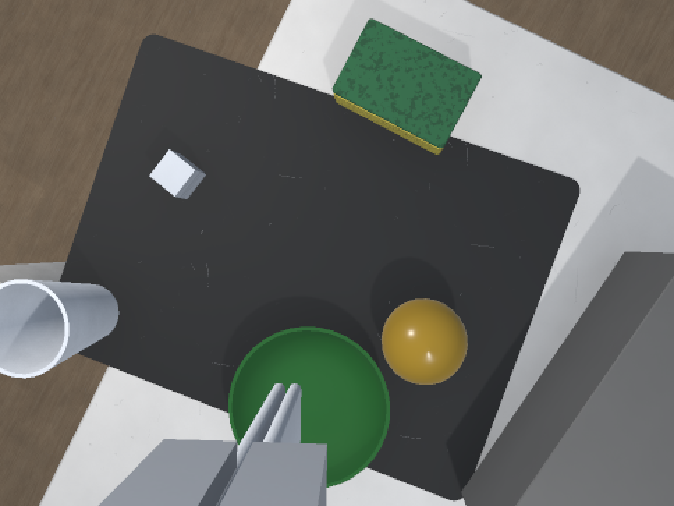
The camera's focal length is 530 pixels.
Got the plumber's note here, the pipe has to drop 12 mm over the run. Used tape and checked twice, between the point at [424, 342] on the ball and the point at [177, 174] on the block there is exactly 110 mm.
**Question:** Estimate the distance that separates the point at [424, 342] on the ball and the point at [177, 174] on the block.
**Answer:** 110 mm.

